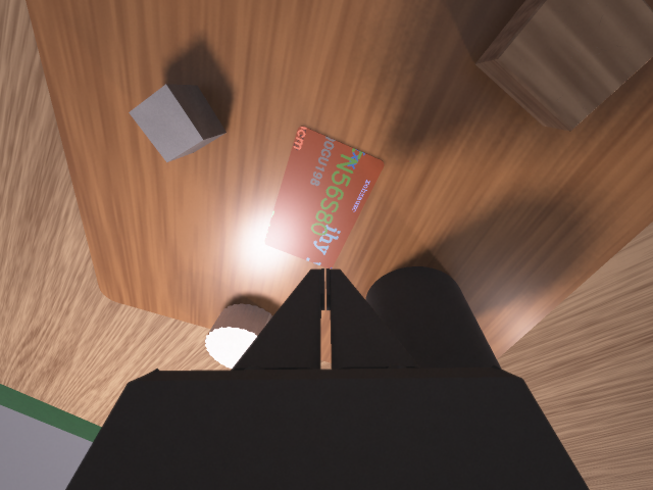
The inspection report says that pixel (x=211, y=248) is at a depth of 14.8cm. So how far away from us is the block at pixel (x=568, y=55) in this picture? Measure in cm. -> 7.6cm.
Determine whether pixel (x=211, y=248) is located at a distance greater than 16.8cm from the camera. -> No.
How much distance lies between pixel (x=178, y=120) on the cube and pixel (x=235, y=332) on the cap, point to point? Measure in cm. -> 11.6cm.
